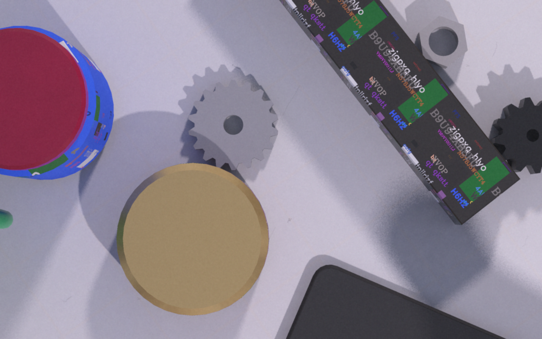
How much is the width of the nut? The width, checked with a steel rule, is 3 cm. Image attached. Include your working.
Actual size = 3.0 cm (as stated)
No estimate is needed, so the answer is 3.0 cm.
